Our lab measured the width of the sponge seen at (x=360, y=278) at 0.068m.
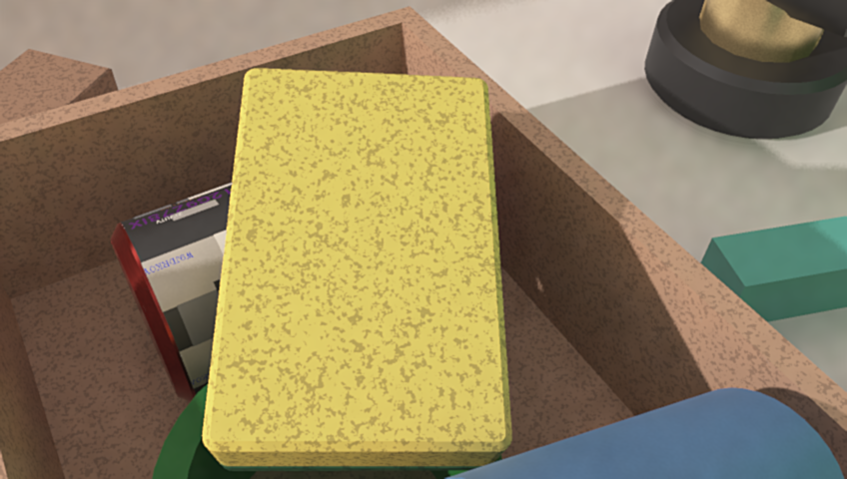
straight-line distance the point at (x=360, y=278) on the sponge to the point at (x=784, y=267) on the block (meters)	0.17
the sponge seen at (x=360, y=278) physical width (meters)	0.068
